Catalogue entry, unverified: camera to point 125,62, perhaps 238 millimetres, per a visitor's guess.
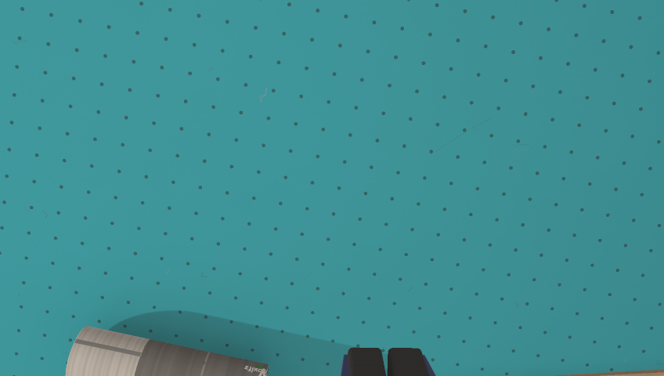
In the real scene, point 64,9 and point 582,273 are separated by 212 millimetres, point to point.
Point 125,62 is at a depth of 211 millimetres.
